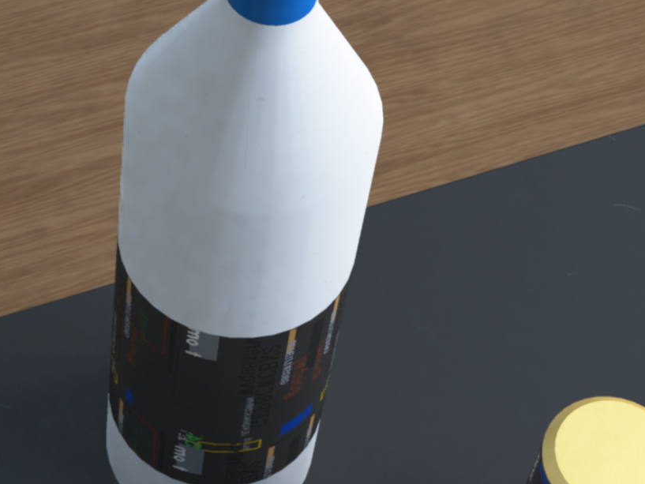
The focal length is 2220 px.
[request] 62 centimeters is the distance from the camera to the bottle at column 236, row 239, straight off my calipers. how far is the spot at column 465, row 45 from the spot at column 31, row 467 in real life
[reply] Approx. 115.8 centimeters
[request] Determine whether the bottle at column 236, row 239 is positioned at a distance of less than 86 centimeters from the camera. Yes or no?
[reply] Yes
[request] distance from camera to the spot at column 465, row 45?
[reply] Approx. 188.6 centimeters
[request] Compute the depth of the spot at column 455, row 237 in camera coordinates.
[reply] Approx. 85 centimeters
